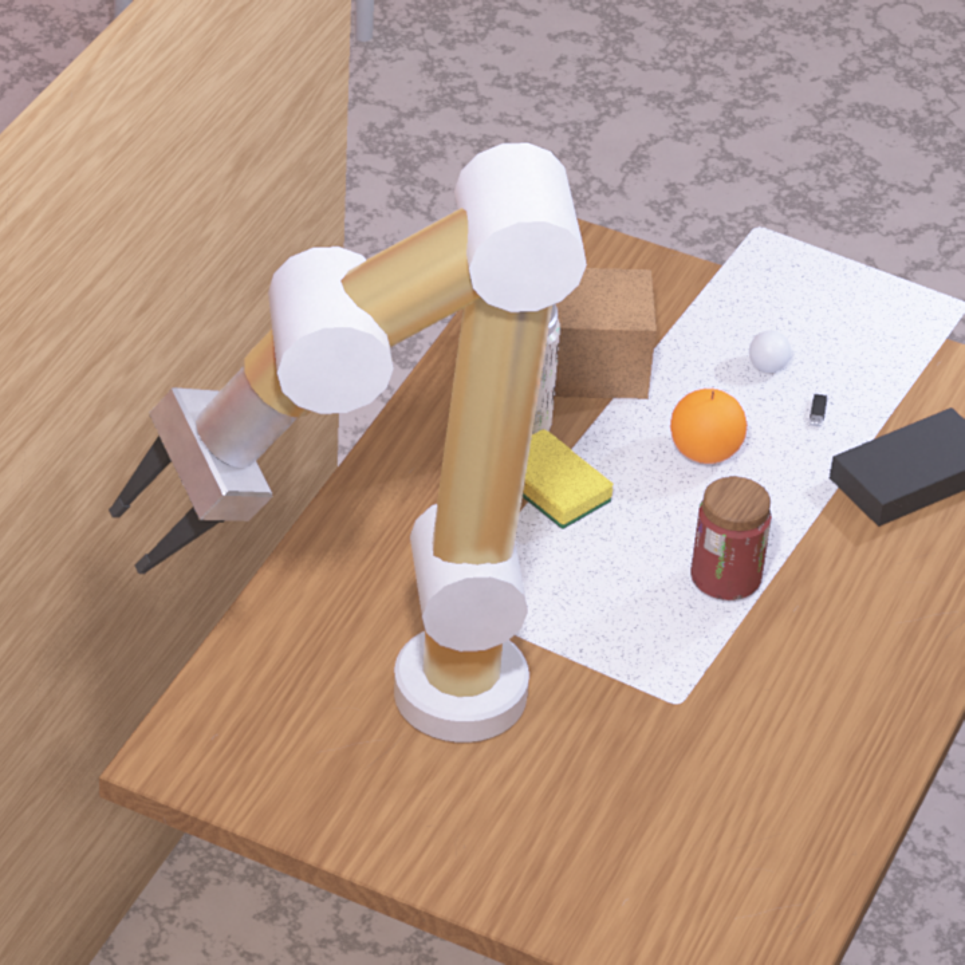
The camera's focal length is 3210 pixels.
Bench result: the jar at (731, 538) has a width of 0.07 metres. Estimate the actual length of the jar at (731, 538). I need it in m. It's 0.12 metres long.
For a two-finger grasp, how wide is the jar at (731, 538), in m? 0.07 metres wide.
